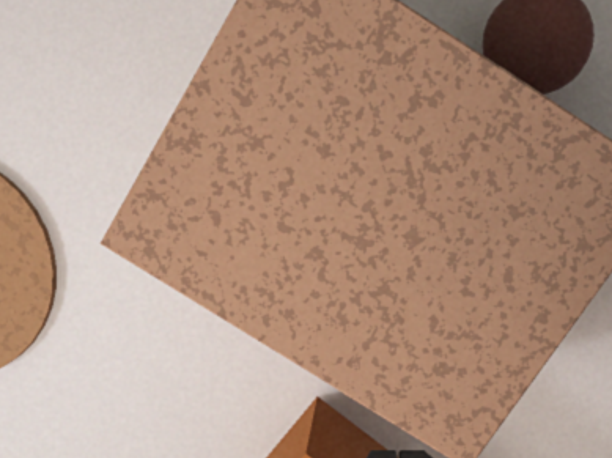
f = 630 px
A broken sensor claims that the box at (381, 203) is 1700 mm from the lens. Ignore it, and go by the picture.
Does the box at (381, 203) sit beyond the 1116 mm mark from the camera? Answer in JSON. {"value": false}
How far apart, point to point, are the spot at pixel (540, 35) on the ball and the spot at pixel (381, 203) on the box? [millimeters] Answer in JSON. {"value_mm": 92}
